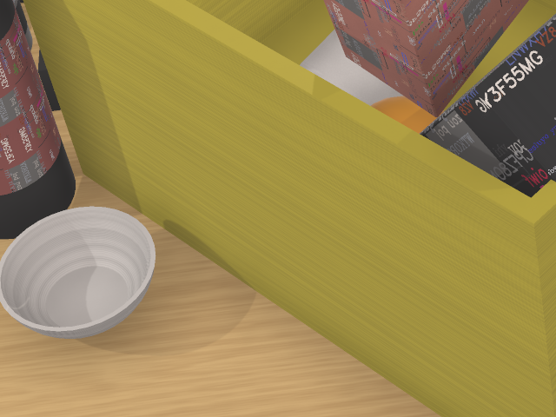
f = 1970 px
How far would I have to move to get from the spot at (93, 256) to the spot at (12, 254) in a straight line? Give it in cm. Approx. 5.1 centimeters
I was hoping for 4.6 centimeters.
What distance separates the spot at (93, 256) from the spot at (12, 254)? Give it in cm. Approx. 5.1 centimeters
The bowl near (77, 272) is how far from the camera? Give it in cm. Approx. 121 centimeters
